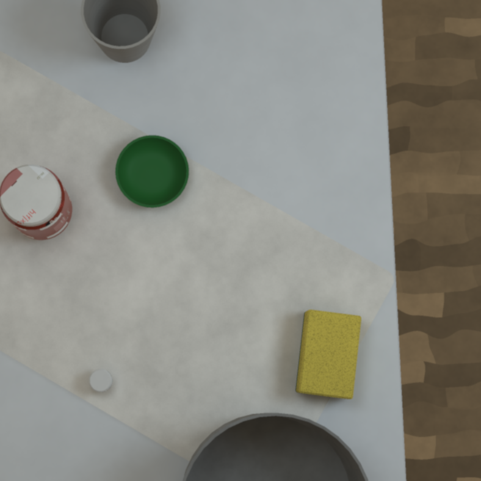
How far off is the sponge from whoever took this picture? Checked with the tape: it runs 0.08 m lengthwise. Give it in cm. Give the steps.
Real size ≈ 8.0 cm (given)
Endpoints: (323, 395), (333, 312)
Size in the image = √((333 − 323)² + (395 − 312)²) = 84 px
Focal length ≈ 1140 px
Distance = focal length × real size ÷ size in the image = 1140 × 8.0 ÷ 84 = 108.6 cm
